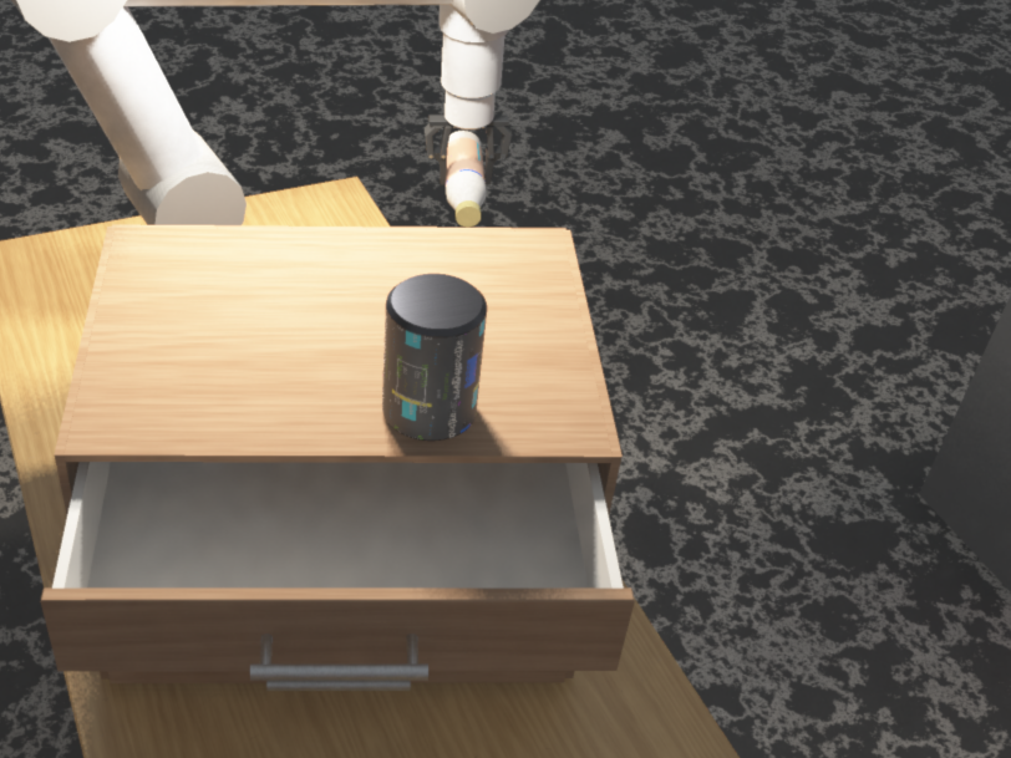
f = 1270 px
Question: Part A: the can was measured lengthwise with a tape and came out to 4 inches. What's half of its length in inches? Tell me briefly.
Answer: It works out to 2 inches.

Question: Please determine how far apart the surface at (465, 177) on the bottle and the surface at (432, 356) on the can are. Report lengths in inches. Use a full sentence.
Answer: From the surface at (465, 177) on the bottle to the surface at (432, 356) on the can it is 22.1 inches.

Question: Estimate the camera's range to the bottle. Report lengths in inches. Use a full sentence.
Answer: The distance from the camera to the bottle is 49.6 inches.

